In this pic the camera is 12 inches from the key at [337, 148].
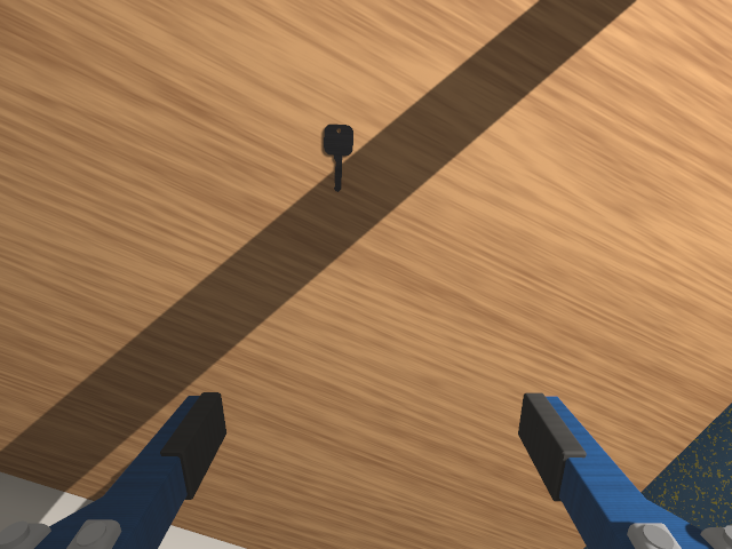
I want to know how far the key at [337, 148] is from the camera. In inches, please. 12
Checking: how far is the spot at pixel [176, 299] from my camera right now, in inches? 14
